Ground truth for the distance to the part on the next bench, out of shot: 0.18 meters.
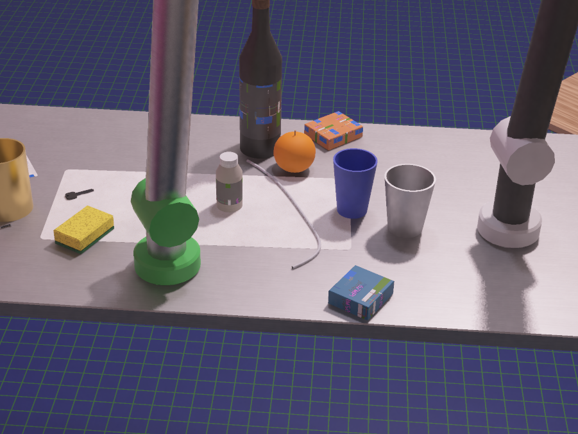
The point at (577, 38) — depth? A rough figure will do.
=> about 4.4 meters
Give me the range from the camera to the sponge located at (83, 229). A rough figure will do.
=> about 1.7 meters
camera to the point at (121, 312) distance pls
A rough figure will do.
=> about 1.6 meters
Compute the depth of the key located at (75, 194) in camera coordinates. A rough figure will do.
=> about 1.9 meters
